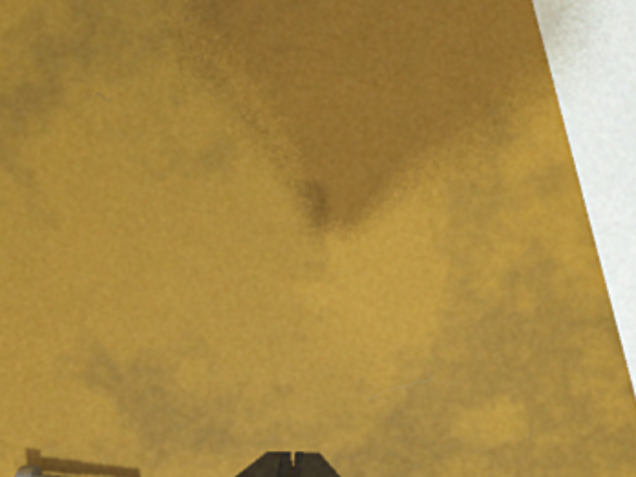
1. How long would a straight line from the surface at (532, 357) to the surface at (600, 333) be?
~2.1 cm
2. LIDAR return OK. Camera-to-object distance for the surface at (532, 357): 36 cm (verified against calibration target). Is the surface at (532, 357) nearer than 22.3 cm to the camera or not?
no
